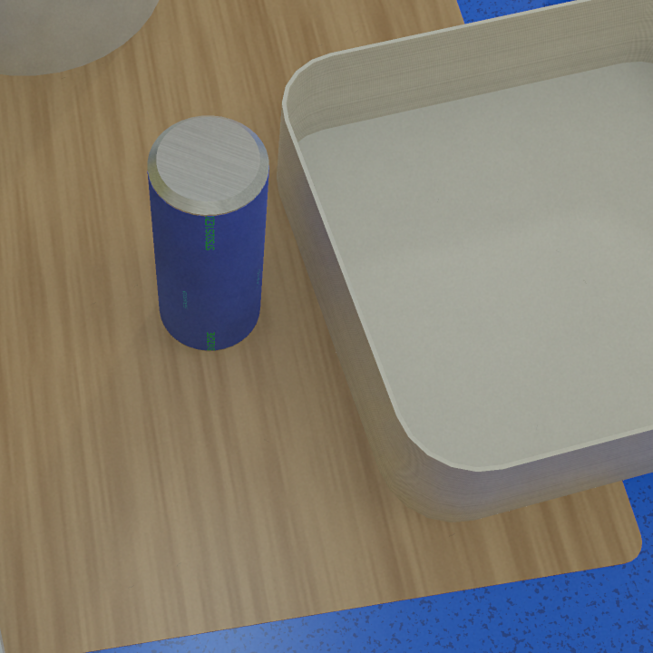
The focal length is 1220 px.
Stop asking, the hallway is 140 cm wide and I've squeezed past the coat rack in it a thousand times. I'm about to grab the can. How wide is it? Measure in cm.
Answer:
About 5.1 cm.
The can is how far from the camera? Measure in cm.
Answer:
About 52.7 cm from the camera.
